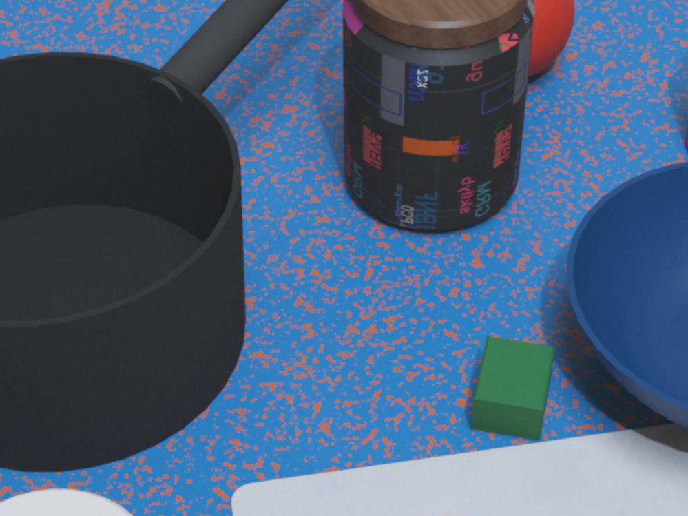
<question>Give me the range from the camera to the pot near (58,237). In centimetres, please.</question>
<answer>79cm</answer>
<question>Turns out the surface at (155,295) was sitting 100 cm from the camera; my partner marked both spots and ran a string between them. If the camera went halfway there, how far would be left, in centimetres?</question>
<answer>50cm</answer>
